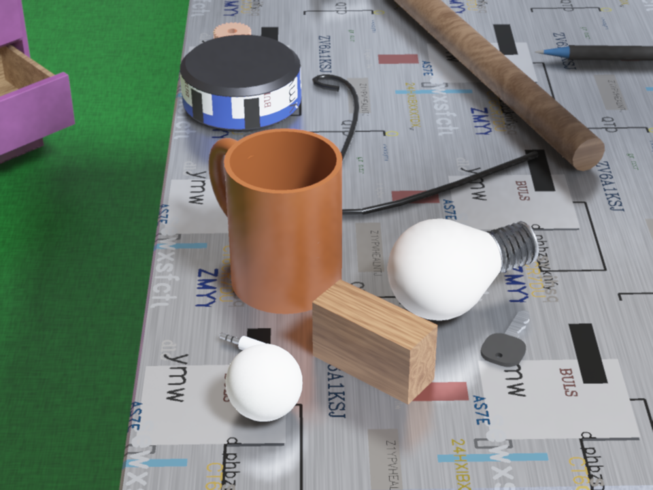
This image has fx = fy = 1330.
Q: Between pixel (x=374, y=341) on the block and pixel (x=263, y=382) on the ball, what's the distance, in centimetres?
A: 6.6 centimetres.
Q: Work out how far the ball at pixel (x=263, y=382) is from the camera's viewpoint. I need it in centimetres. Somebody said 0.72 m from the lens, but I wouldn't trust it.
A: 67 centimetres.
